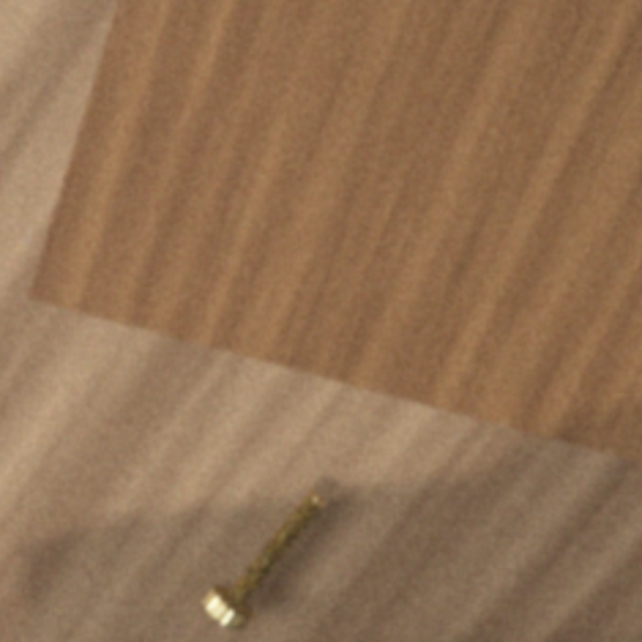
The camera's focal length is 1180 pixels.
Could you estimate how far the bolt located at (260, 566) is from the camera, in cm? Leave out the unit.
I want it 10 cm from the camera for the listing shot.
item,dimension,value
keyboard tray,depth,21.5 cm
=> 16.3
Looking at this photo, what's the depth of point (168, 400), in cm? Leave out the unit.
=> 15.5
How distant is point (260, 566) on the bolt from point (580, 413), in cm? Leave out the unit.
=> 5.2
